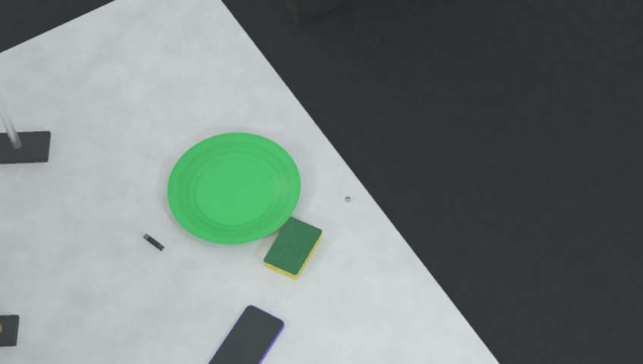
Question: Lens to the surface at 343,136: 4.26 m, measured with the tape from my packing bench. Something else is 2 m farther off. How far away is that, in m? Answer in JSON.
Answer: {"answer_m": 6.26}

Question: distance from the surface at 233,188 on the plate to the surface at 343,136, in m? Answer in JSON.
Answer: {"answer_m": 1.32}

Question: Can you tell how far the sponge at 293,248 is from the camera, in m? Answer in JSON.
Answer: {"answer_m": 2.86}

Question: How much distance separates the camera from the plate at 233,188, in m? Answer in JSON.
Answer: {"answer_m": 2.98}

